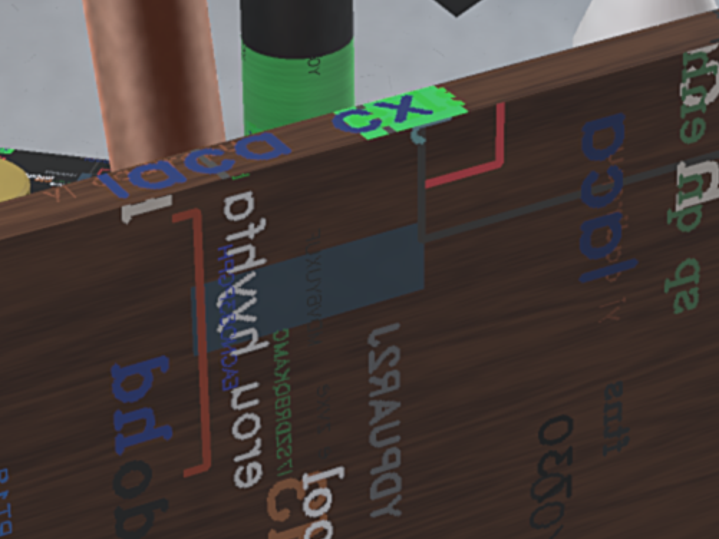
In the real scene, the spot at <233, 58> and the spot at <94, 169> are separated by 6.7 feet, point to point.
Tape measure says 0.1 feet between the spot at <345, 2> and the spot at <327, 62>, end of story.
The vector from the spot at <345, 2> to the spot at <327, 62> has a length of 0.1 feet.
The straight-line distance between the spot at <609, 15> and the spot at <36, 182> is 1 foot.
